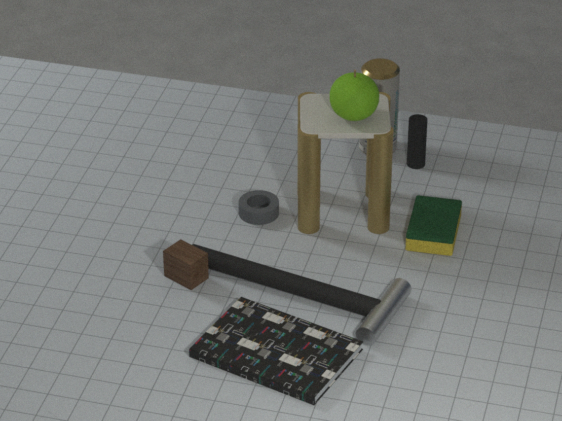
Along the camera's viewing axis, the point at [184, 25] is 447 centimeters out.
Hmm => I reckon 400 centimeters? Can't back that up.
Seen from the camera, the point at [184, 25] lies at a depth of 447 centimeters.
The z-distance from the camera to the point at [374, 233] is 240 centimeters.
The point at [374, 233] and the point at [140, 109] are 45 centimeters apart.
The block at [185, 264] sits 228 centimeters from the camera.
